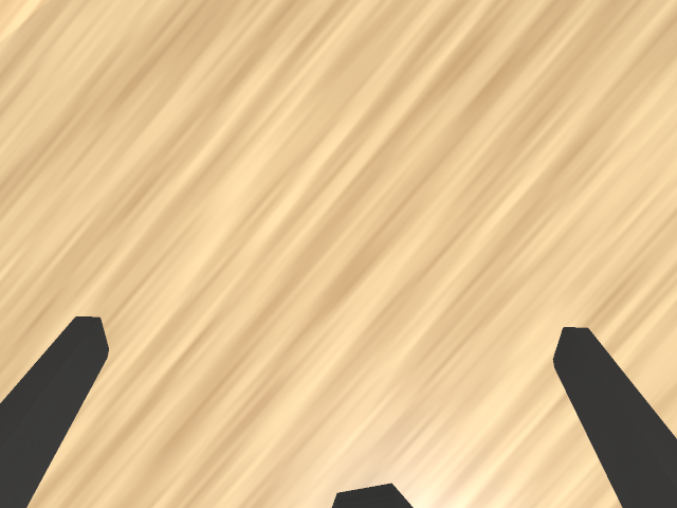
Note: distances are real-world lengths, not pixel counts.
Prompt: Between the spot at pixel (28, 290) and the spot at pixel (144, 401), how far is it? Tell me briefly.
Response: Roughly 4.2 centimeters.

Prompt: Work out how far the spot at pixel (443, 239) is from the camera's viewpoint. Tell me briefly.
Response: Maybe 13.1 centimeters.

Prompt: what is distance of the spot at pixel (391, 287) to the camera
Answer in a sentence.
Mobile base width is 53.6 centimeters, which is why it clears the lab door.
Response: Its depth is about 13.1 centimeters.

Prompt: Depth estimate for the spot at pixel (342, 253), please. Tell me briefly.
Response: 13.1 centimeters, roughly.

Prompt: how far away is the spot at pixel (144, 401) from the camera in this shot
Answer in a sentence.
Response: It's 13.2 centimeters away.

